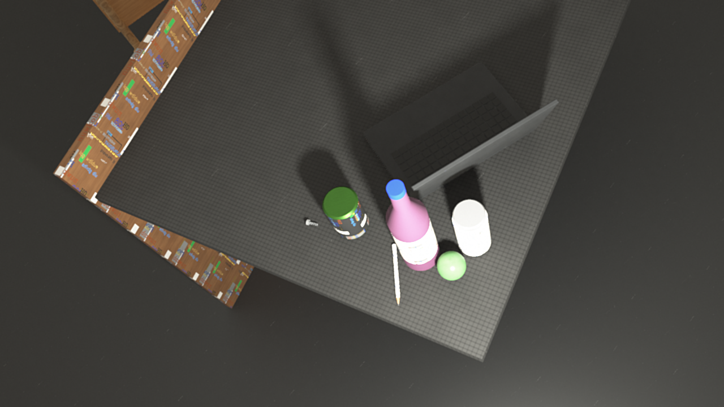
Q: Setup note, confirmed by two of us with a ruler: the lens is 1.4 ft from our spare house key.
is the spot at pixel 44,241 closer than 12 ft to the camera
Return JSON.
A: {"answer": true}
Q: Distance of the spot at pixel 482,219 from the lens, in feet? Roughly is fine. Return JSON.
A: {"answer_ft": 4}
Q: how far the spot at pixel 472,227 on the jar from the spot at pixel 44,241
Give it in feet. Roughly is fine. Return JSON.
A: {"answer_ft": 7}
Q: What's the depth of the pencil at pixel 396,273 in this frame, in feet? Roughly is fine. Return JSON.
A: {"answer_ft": 5}
